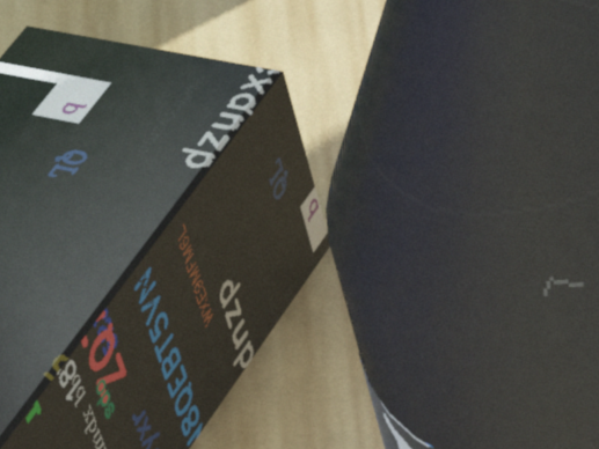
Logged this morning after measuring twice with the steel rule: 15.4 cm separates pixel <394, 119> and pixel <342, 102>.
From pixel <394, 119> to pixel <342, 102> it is 15.4 cm.
